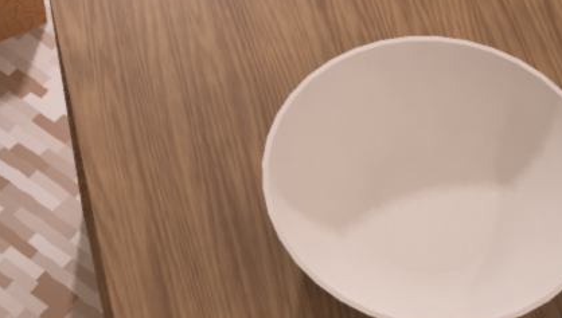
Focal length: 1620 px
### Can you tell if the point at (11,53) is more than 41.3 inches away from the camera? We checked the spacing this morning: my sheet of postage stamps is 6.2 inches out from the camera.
Yes

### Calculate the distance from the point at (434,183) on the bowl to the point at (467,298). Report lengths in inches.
2.9

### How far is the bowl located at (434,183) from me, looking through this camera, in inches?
34.5

